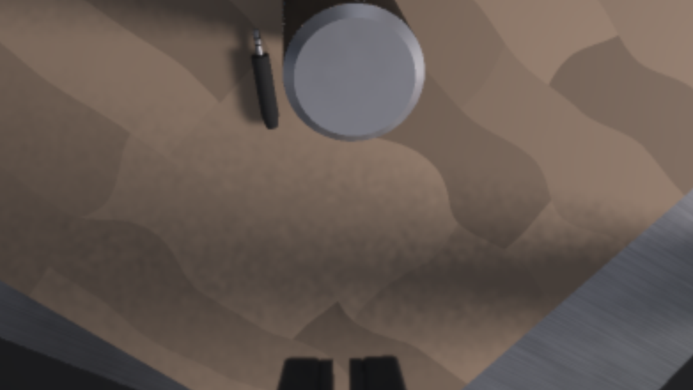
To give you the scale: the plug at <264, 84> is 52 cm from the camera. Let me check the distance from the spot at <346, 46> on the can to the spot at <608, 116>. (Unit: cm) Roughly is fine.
I get 29 cm.

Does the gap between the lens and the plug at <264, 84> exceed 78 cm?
No.

